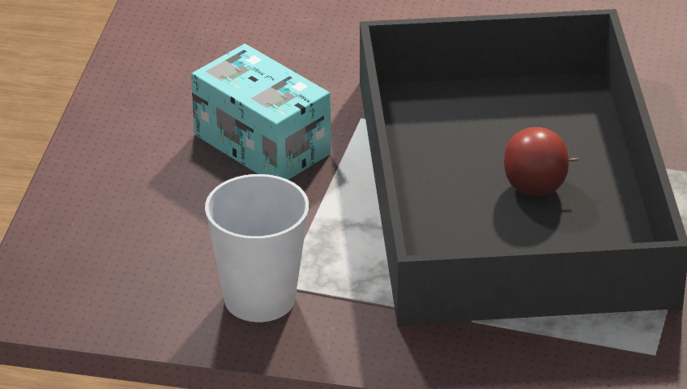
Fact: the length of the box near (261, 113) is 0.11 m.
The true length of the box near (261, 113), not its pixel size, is 0.11 m.
